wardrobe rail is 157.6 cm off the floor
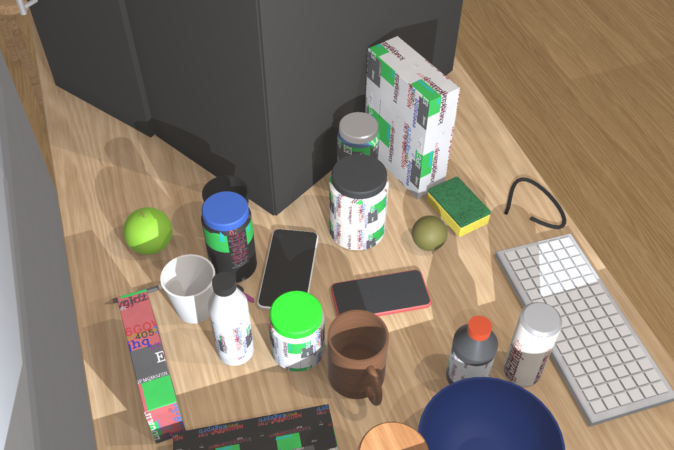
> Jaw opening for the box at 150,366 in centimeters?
4.2 cm
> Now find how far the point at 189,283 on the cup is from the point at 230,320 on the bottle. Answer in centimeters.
16.9 cm
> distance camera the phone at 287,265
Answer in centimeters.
119.4 cm
